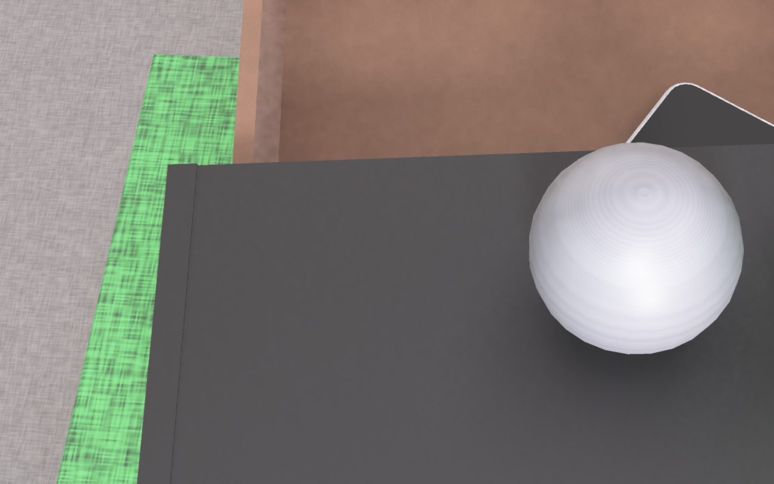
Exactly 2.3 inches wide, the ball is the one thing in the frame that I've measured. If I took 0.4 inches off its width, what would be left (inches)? 1.9 inches
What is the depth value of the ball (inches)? ~14.3 inches
